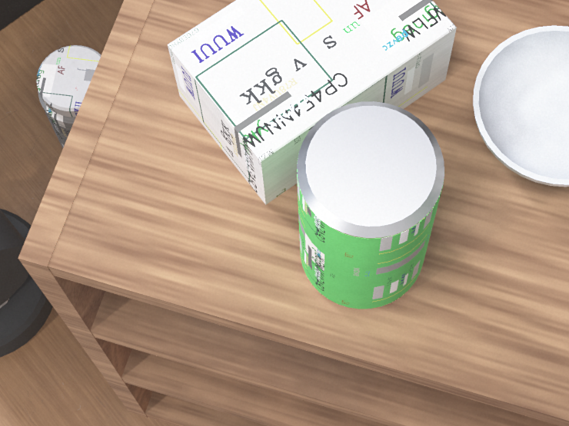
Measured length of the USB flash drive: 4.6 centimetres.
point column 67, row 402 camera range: 106.5 centimetres
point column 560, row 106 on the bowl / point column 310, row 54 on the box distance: 15 centimetres
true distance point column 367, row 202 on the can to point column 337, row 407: 26.4 centimetres
